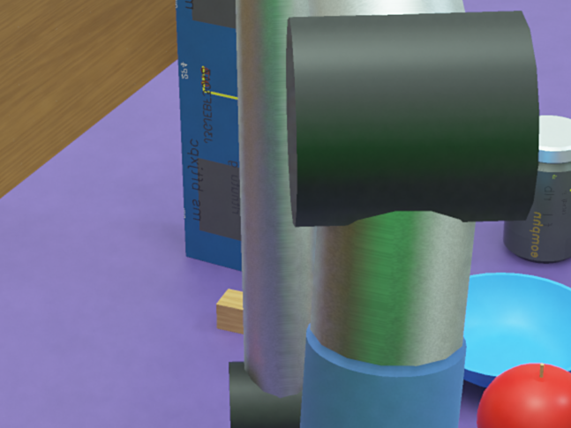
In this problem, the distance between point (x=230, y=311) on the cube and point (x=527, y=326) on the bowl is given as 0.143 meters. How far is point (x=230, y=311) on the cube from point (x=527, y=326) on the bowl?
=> 0.143 meters
